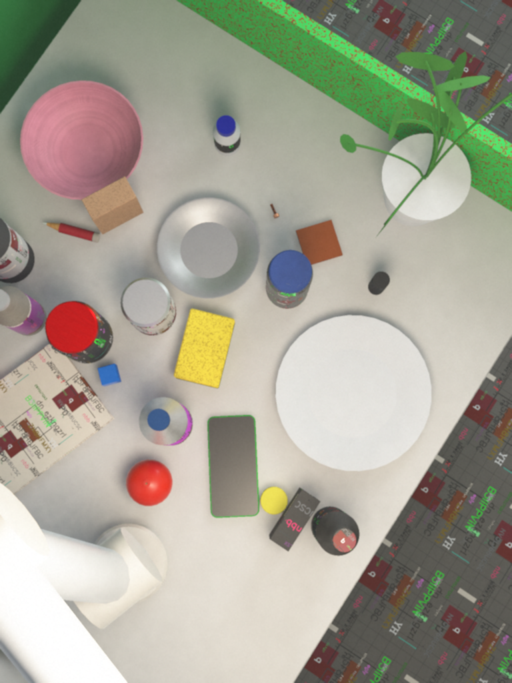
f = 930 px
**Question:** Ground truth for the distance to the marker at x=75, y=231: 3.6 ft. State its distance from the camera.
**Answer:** 3.6 ft from the camera.

